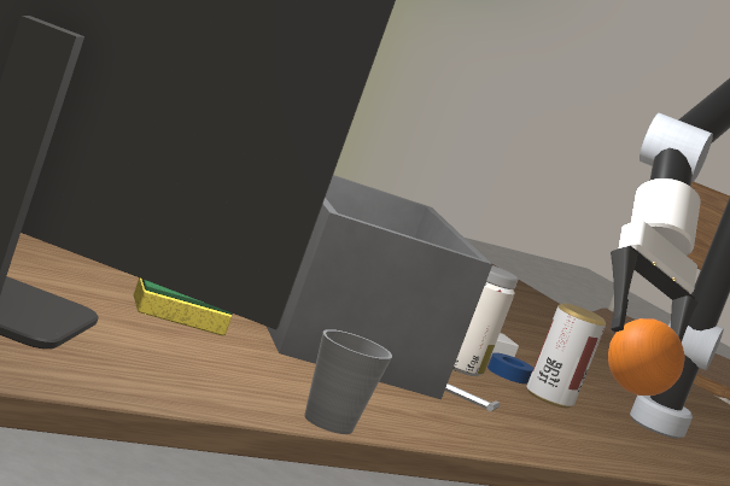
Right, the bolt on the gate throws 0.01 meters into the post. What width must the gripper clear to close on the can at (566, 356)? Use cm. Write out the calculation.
Distance from the camera ≈ 201.9 cm
Opposite edges: (542, 346), (589, 365)
Apparent span = √((589 - 542)² + (365 - 346)²) = 51 px
Focal length ≈ 1590 px
True span = distance from the camera × apparent span / focal length = 201.9 × 51 / 1590 = 6.5 cm
